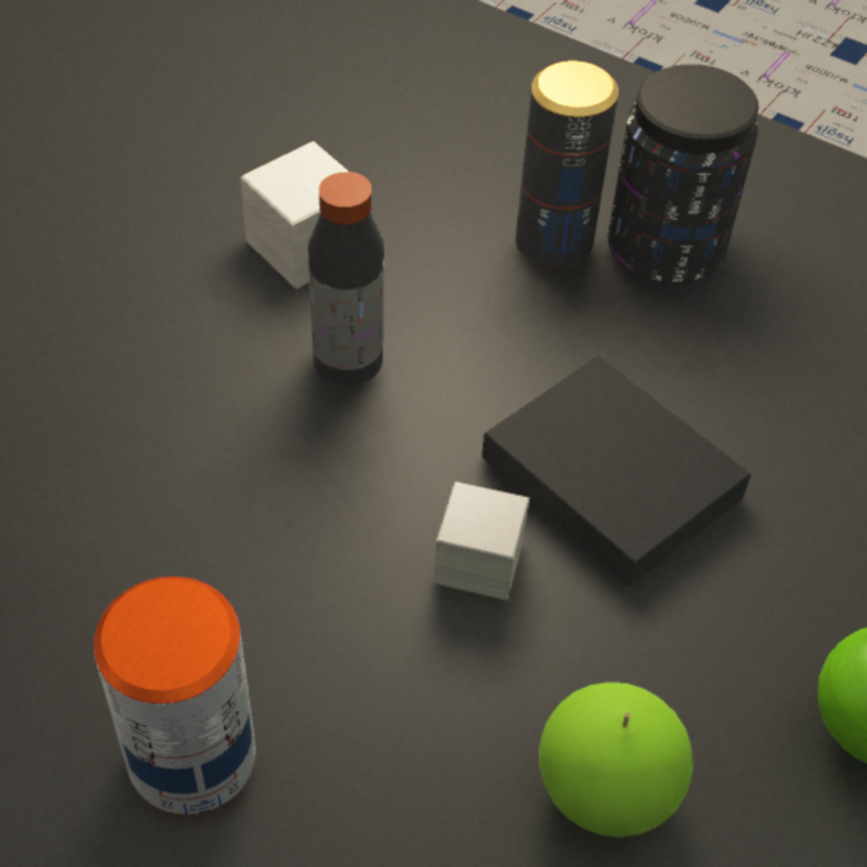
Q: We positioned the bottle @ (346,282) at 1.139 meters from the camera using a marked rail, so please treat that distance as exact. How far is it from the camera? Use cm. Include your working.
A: Depth ~ 113.9 cm (your figure)
There's nothing to calculate: the depth is 113.9 cm.
